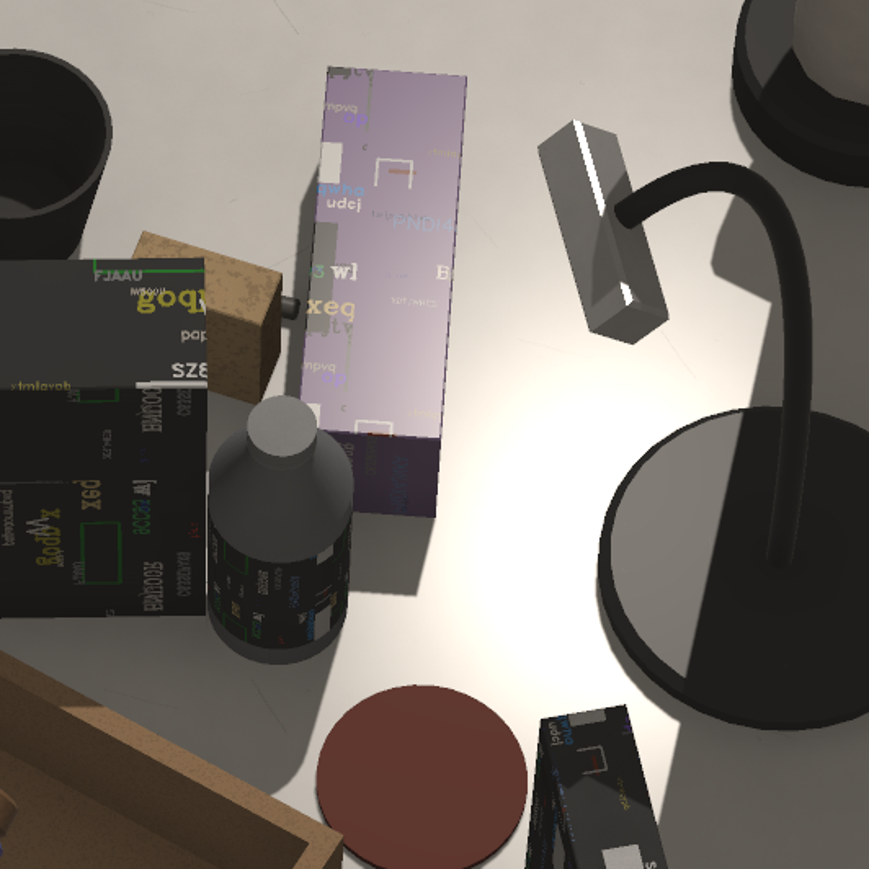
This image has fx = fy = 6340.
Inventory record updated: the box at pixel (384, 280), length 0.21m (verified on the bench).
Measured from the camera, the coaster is 2.86m away.
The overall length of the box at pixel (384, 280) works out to 0.21m.
